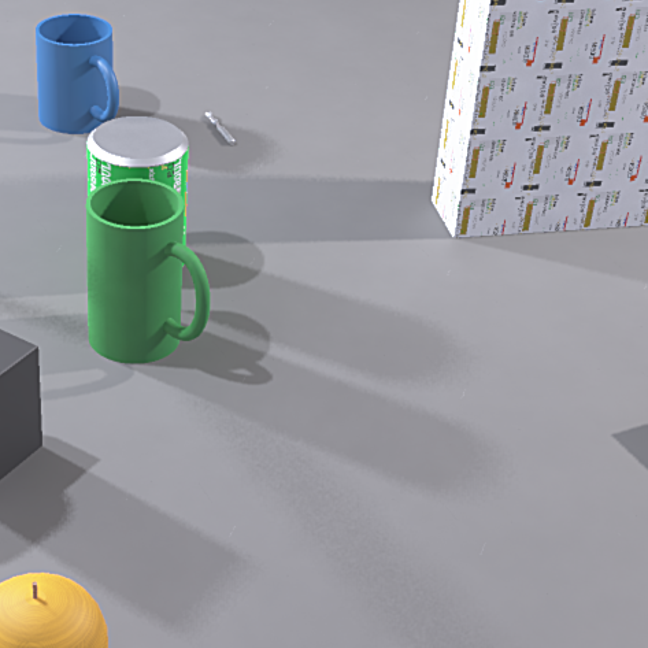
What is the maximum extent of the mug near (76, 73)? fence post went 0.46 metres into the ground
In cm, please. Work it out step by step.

Distance from the camera ≈ 129.1 cm
Opposite edges: (75, 14), (79, 133)
Apparent size = sqrt((79 - 75)^2 + (133 - 14)^2) = 119 px
Focal length ≈ 1450 px
True size = distance from the camera * apparent size / focal length = 129.1 * 119 / 1450 = 10.6 cm
